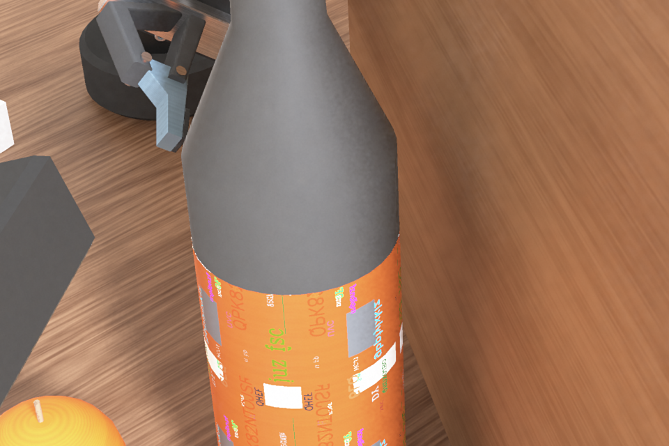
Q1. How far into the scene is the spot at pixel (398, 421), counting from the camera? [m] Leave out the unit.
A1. 0.605

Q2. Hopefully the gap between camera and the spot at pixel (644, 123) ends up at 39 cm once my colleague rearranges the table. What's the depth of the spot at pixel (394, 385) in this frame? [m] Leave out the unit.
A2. 0.59

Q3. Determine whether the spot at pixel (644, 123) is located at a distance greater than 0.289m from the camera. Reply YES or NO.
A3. YES.

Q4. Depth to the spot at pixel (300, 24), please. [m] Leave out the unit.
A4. 0.5

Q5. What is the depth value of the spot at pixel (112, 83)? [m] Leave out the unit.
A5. 0.896

